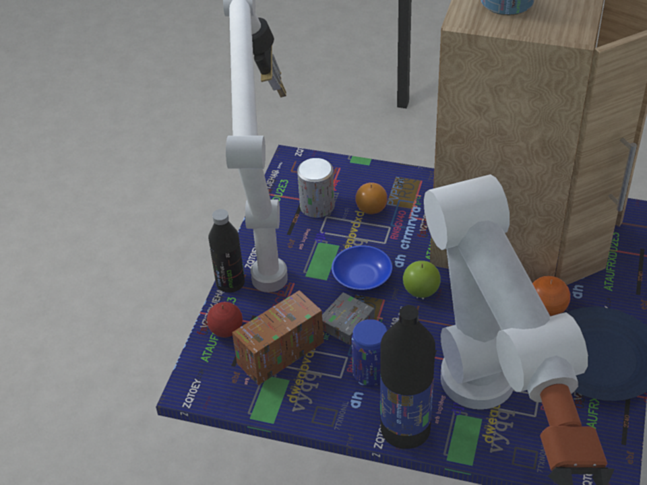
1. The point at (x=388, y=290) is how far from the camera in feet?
Somewhere near 6.9 feet.
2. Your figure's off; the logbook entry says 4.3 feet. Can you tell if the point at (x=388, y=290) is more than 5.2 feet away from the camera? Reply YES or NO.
NO
